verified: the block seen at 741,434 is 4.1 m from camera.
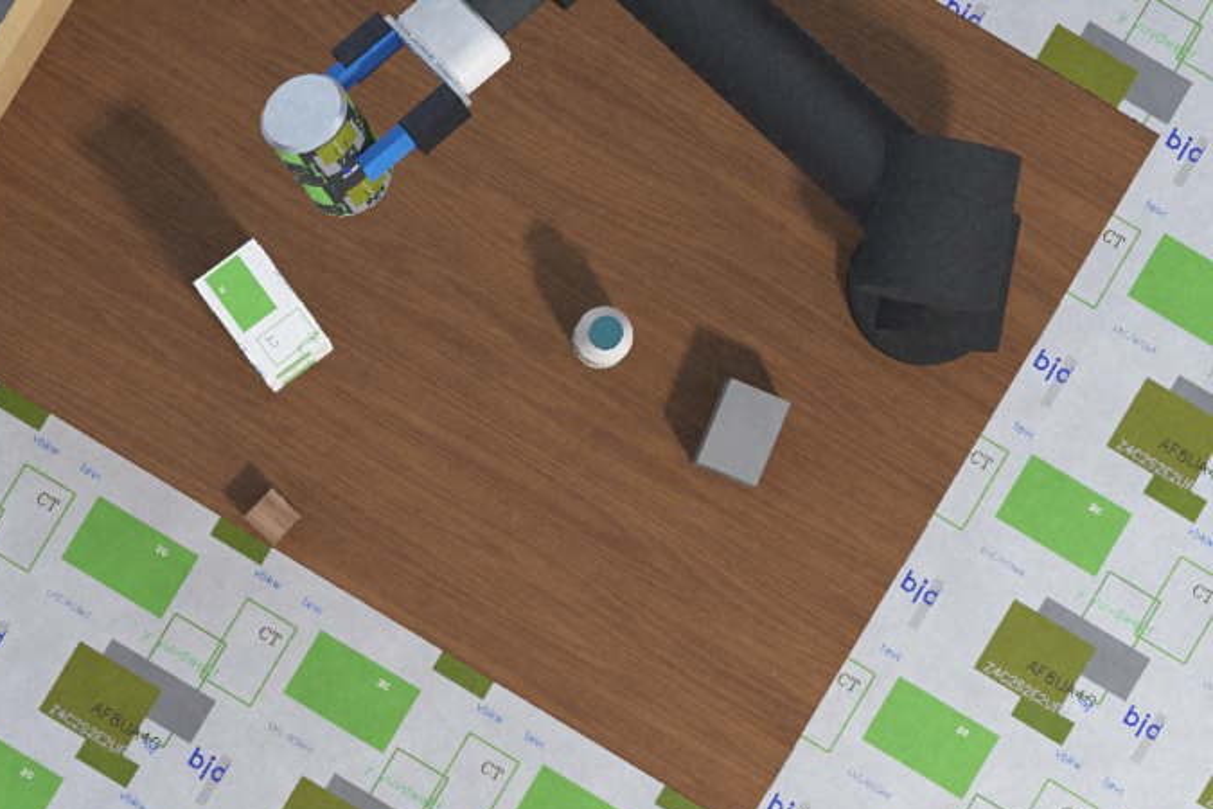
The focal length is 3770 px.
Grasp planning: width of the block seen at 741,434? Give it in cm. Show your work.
Depth ≈ 410.0 cm (from the question)
Opposite edges: (711, 420), (771, 445)
Span in pixels = √((771 − 711)² + (445 − 420)²) = 65 px
True span = depth × span in pixels ÷ focal length = 410.0 × 65 ÷ 3770 = 7.1 cm
